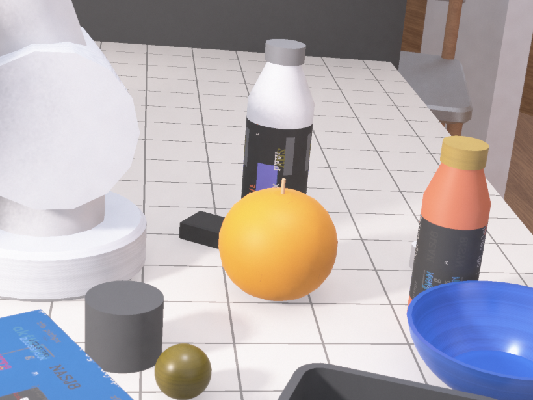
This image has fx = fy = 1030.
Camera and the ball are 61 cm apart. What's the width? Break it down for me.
Distance ~ 61.0 cm, as given
Endpoints: (157, 384), (208, 359)
Apparent span = sqrt((208 - 157)**2 + (384 - 359)**2) = 57 px
True span = distance * apparent span / focal length = 61.0 * 57 / 1030 = 3.4 cm
